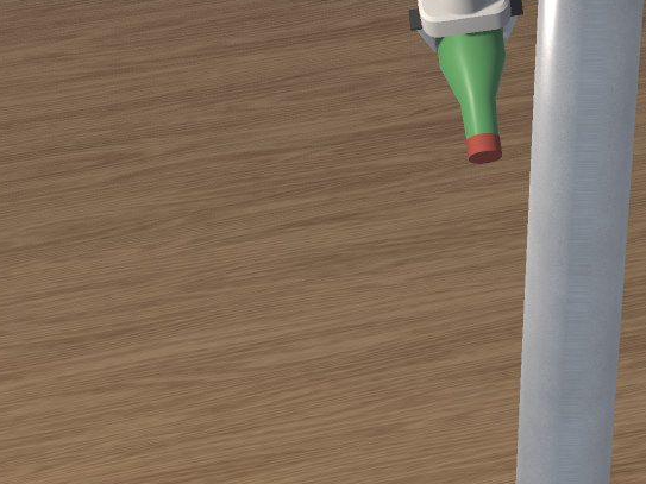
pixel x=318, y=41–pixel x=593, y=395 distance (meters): 2.49
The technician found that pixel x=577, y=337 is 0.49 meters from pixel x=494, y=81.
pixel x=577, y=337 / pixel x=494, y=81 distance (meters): 0.49
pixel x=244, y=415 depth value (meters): 3.17
